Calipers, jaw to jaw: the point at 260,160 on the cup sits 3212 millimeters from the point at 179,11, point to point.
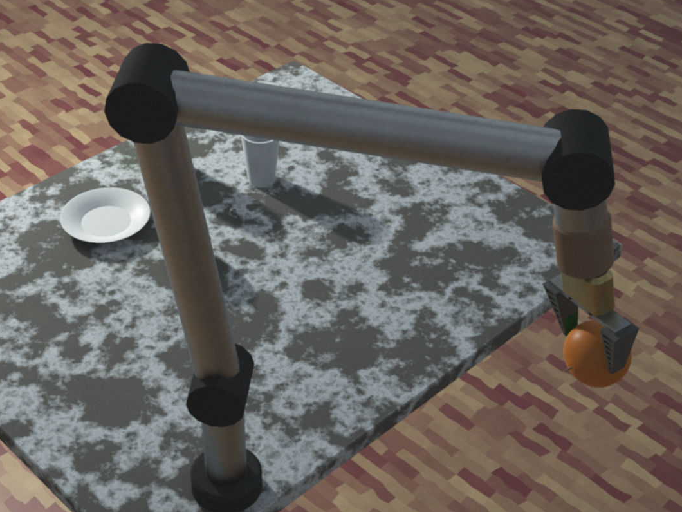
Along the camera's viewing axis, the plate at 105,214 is 2517 millimeters out.
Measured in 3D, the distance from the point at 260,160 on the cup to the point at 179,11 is 3212 millimeters.
